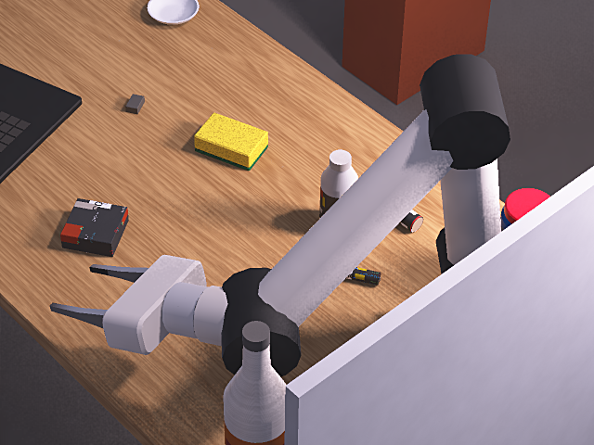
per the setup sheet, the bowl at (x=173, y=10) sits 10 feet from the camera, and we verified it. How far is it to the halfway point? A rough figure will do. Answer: 5 feet
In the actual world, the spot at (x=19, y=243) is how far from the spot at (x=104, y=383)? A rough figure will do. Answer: 1 foot
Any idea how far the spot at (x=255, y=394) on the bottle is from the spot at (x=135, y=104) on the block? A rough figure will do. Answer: 3 feet
